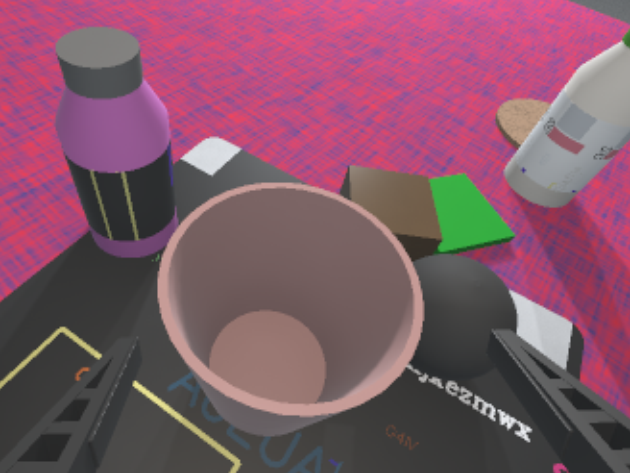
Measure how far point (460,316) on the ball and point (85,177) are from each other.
approximately 167 mm

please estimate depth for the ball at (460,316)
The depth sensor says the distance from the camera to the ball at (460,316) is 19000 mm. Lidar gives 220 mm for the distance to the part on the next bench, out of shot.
That 19000 mm doesn't fit this picture. I'd estimate 175 mm.

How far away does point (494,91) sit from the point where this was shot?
approximately 401 mm

